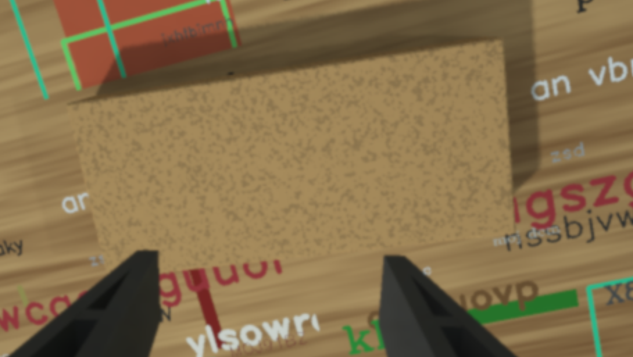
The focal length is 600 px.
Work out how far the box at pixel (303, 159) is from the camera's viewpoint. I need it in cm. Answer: 23.4
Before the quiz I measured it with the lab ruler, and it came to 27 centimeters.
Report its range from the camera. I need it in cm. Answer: 27
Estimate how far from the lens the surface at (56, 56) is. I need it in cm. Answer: 29.6
